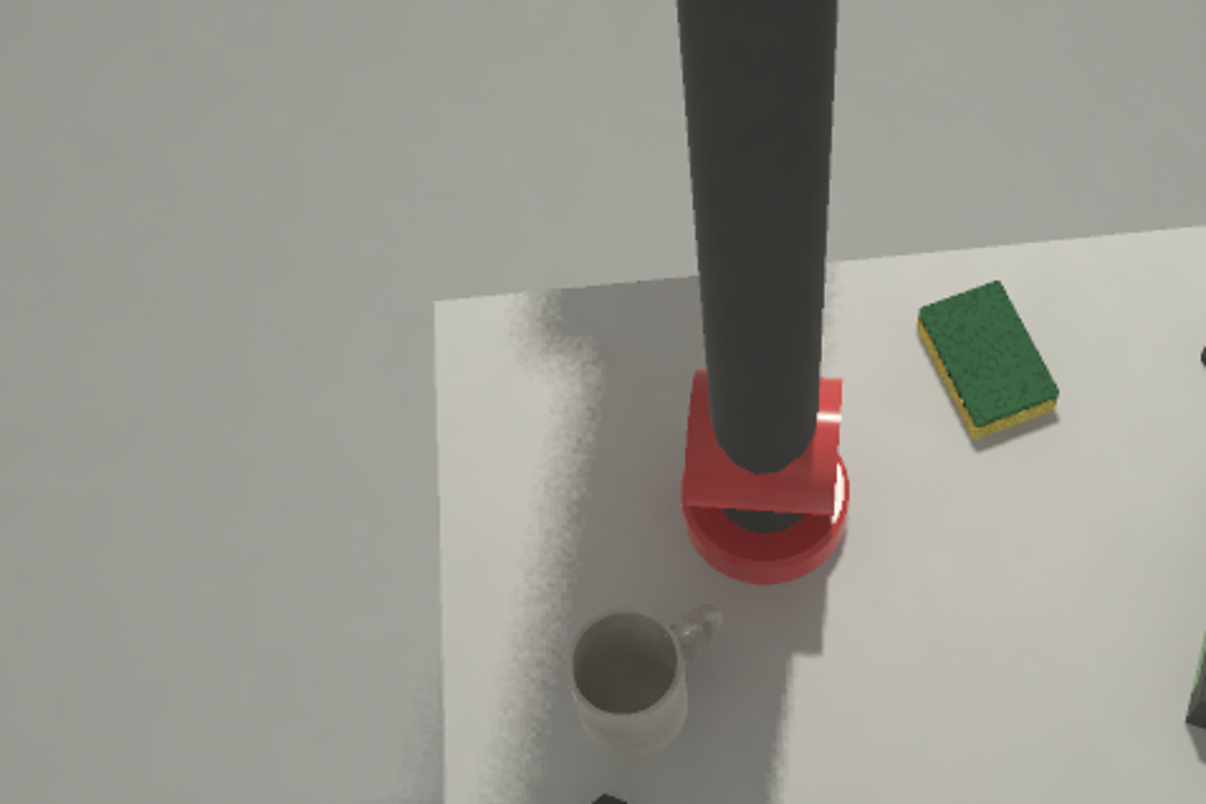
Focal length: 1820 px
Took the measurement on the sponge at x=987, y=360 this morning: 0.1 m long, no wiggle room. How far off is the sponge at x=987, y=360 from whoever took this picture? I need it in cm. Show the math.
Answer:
Actual size = 10.0 cm (as stated)
Edges: (956, 295), (1019, 422)
Size in pixels = √((1019 − 956)² + (422 − 295)²) = 142 px
Depth = focal length × actual size / size in pixels = 1820 × 10.0 / 142 = 128.2 cm
